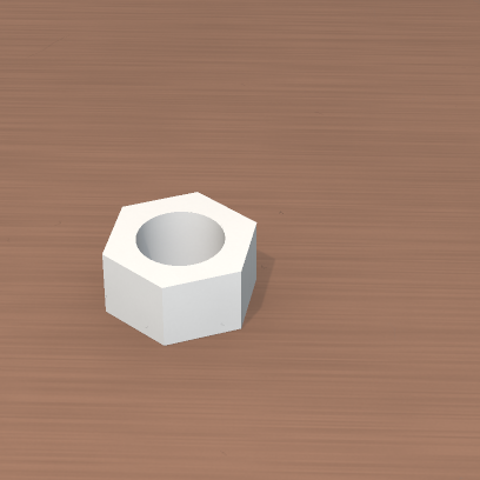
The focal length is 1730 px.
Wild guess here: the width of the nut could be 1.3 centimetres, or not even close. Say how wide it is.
4.3 centimetres
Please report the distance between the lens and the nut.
46 centimetres
